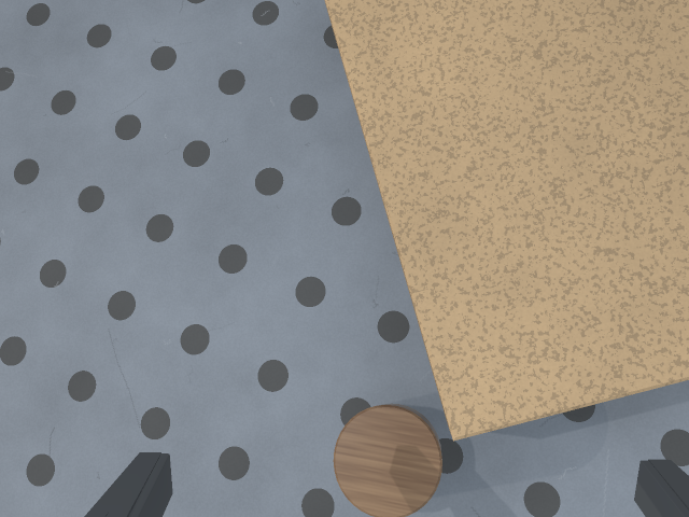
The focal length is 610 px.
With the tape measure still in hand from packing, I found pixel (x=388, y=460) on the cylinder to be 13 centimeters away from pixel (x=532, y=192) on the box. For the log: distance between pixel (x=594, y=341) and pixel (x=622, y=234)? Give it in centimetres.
4 cm.

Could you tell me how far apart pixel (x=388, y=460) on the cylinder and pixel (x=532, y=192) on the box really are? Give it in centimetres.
13 cm.

